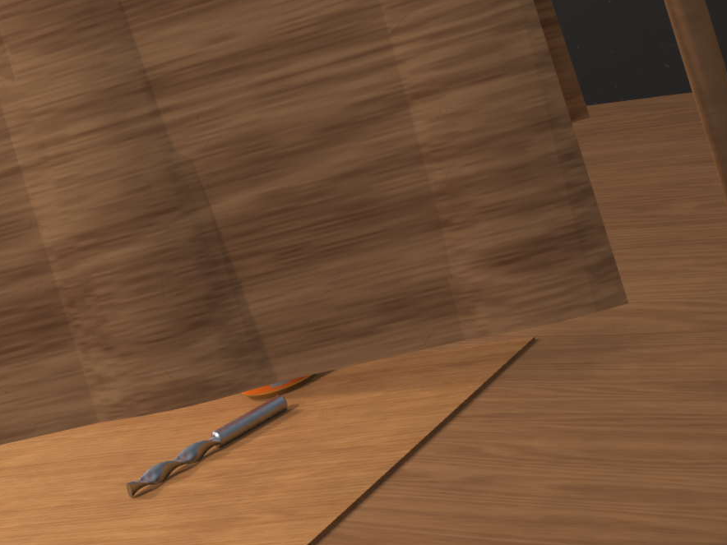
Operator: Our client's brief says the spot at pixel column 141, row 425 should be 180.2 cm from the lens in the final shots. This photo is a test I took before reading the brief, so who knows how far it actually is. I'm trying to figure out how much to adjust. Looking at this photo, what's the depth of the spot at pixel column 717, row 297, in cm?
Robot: I'd say 119.8 cm.
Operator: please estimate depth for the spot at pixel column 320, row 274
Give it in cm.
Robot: That's 78.4 cm.
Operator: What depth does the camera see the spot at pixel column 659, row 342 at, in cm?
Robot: It's about 115.7 cm away.
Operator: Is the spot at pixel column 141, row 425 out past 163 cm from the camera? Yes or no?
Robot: no
